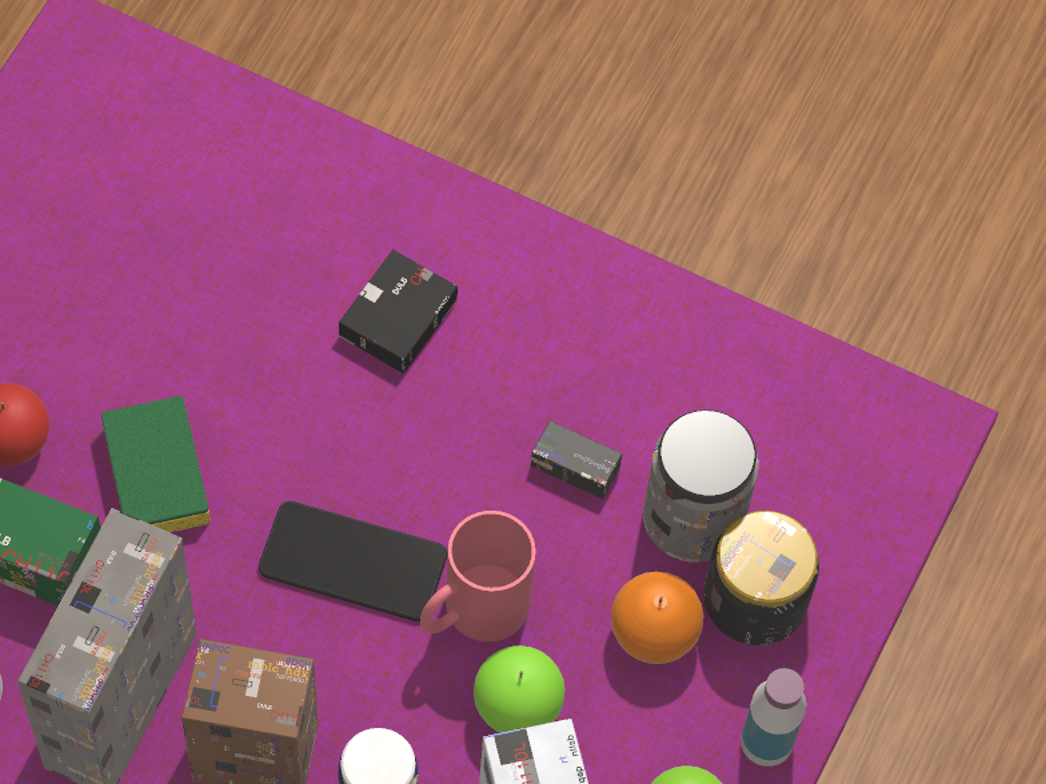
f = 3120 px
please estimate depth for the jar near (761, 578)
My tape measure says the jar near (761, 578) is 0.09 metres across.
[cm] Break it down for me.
Actual size ≈ 9.0 cm (as stated)
Endpoints: (710, 562), (811, 593)
Apparent size = √((811 − 710)² + (593 − 562)²) = 106 px
Distance from the camera = focal length × actual size / apparent size = 3120 × 9.0 / 106 = 264.9 cm
